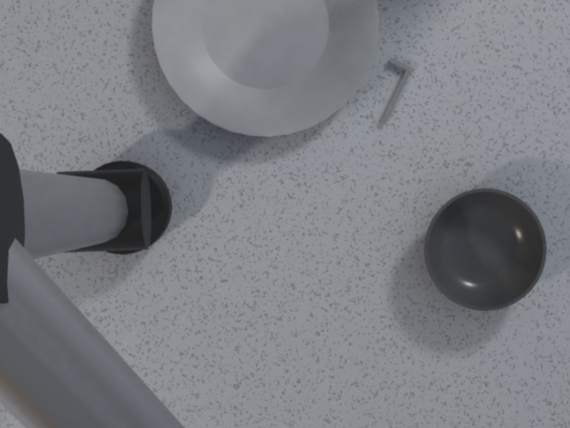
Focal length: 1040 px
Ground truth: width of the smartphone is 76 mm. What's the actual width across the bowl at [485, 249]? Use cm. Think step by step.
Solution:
Distance from the camera ≈ 90.0 cm
Opposite edges: (442, 206), (528, 292)
Apparent size = √((528 - 442)² + (292 - 206)²) = 122 px
Physical size = distance from the camera × apparent size / focal length = 90.0 × 122 / 1040 = 10.6 cm
